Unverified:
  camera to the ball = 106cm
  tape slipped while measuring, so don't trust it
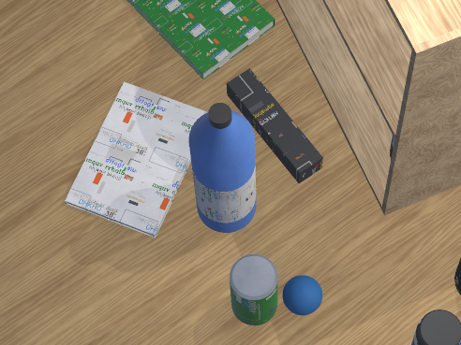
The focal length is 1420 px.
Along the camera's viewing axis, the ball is 198cm out.
